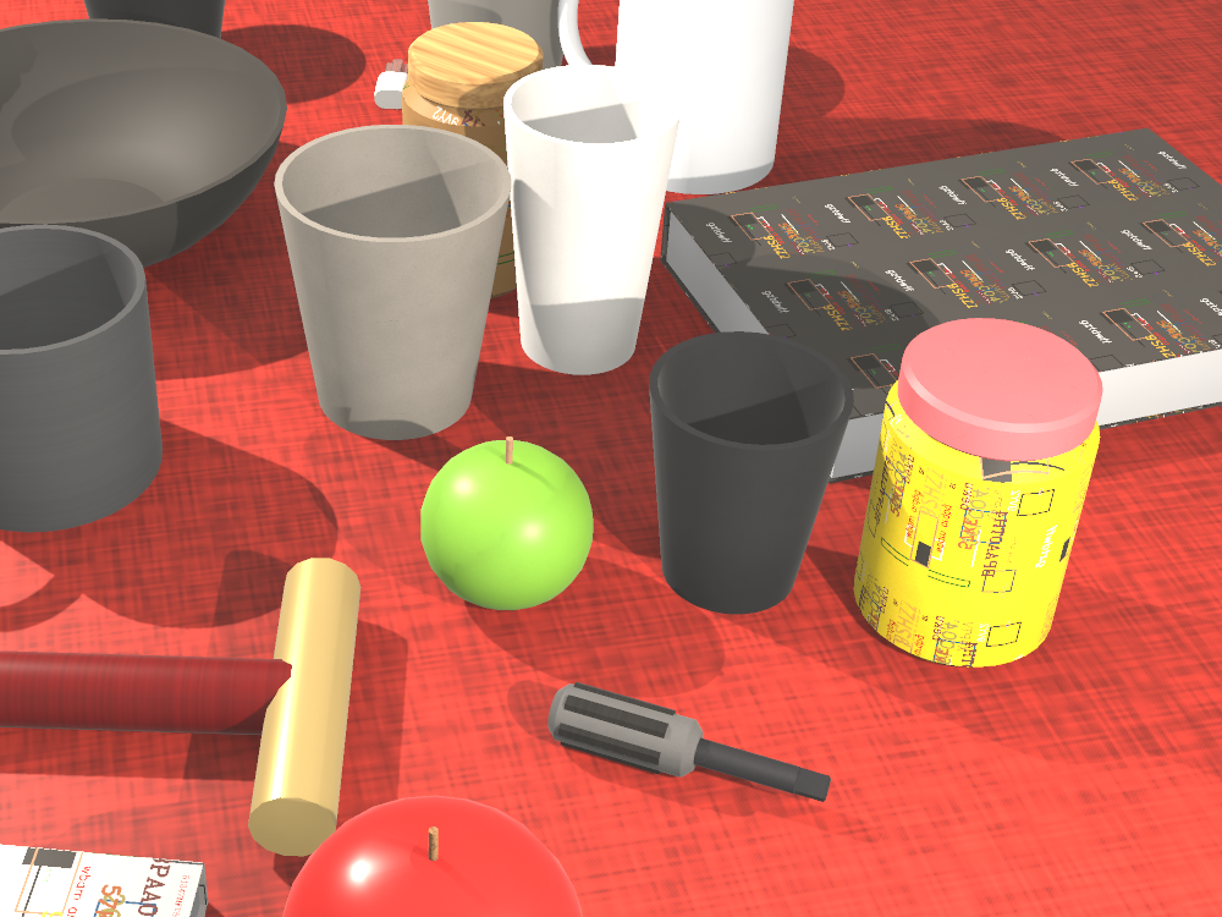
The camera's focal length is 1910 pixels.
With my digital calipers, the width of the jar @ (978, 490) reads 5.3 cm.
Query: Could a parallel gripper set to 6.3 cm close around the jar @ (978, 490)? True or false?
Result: True
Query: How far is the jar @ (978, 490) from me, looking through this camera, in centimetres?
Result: 48.3
